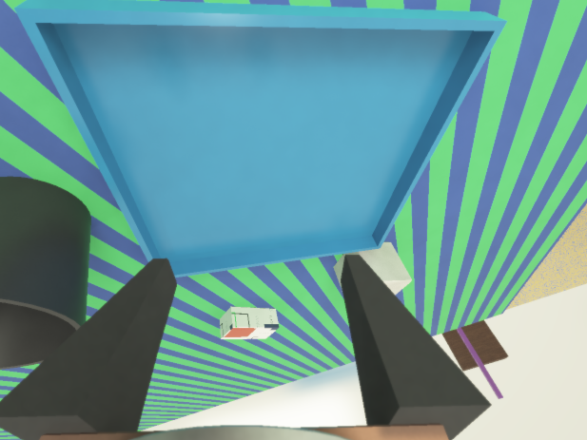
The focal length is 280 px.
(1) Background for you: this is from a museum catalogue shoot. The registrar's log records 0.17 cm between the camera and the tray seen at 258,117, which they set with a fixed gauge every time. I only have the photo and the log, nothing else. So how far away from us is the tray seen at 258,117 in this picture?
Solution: 0.17 cm can't be right. It looks like about 0.165 m.
